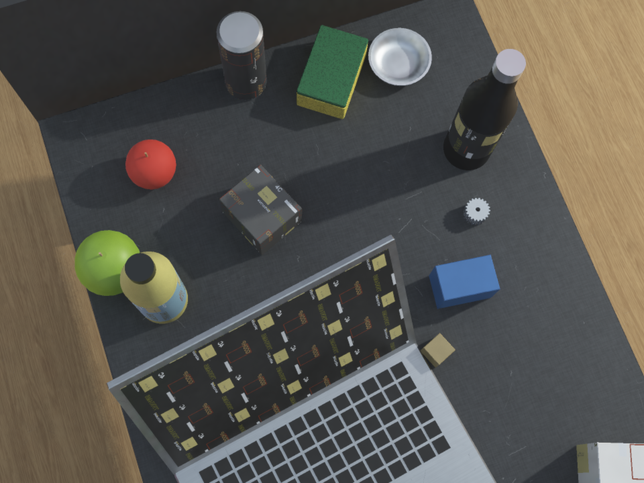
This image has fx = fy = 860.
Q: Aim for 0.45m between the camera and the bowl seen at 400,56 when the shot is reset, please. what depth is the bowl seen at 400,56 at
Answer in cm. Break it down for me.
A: Physical size ≈ 8.1 cm
Endpoints: (368, 57), (431, 57)
Size in pixels = 431 - 368 = 63 px
Depth = focal length * physical size / size in pixels = 860 * 8.1 / 63 = 110.6 cm
